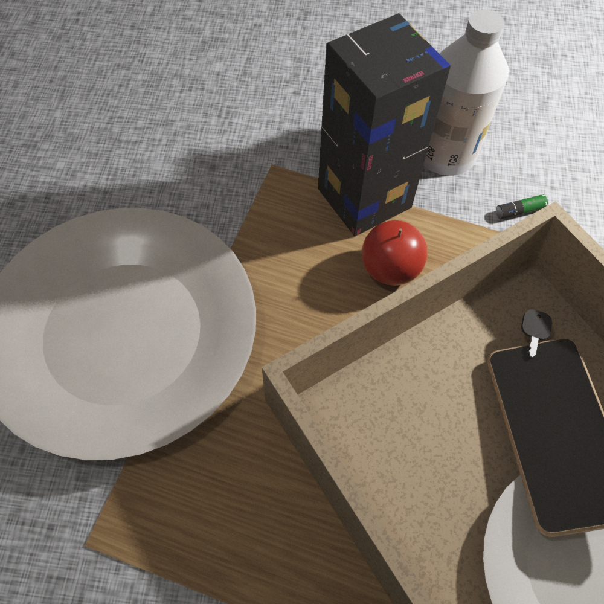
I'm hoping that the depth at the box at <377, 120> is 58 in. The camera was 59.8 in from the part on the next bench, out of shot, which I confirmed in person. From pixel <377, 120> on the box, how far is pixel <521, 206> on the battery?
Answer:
8.7 in
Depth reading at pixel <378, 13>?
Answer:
31.3 in
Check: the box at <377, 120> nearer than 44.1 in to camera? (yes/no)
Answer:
yes
